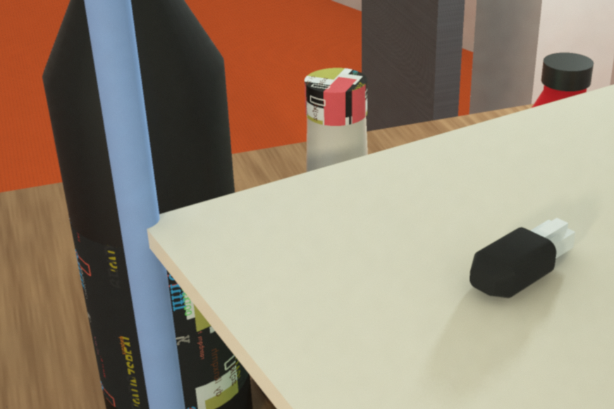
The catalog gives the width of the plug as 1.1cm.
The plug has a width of 1.1cm.
